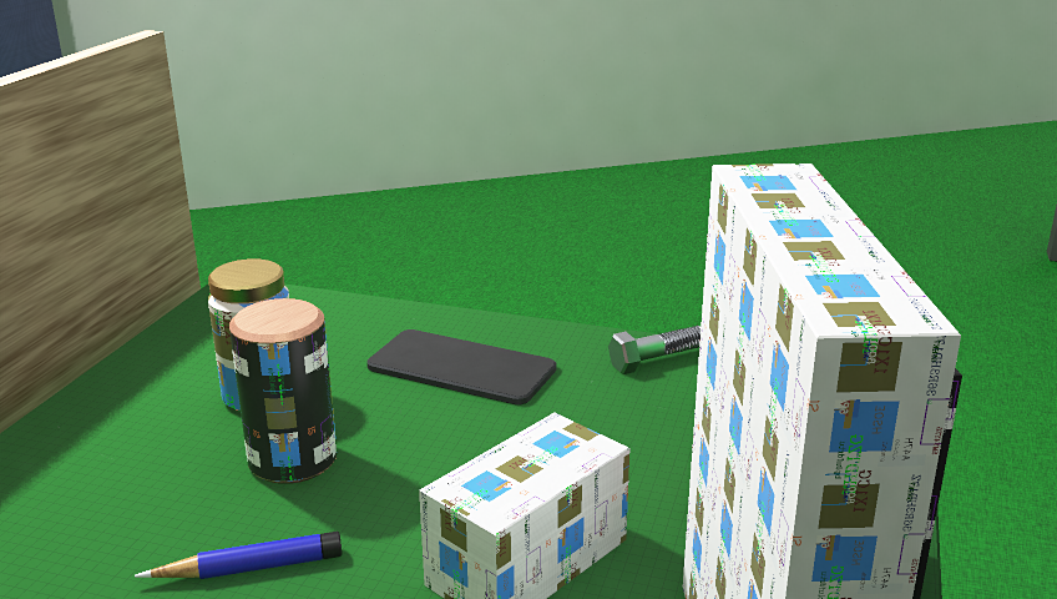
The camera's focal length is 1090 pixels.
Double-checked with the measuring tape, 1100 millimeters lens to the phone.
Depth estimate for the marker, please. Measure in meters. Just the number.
0.819
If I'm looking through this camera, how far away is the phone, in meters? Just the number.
1.1
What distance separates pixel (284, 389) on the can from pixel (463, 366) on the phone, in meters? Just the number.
0.249
